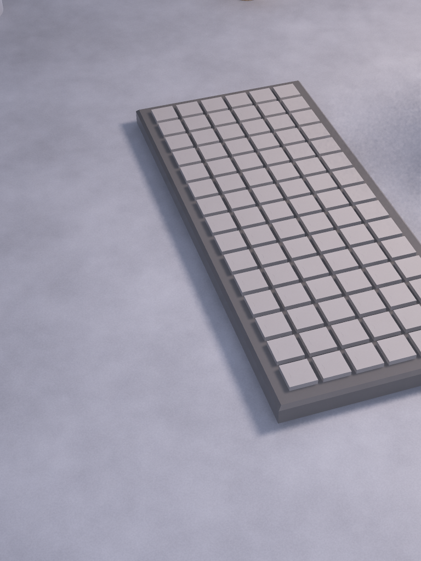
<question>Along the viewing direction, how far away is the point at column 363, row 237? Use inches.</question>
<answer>Approximately 22.7 in.</answer>
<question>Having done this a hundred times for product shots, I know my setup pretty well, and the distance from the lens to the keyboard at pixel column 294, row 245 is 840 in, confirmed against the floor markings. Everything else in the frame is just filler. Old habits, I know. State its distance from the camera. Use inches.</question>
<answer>840 in can't be right. It looks like about 22.5 in.</answer>
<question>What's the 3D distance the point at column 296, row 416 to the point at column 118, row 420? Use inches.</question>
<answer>Close to 3.7 in.</answer>
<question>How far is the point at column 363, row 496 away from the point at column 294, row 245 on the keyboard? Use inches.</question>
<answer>approx 6.8 in</answer>
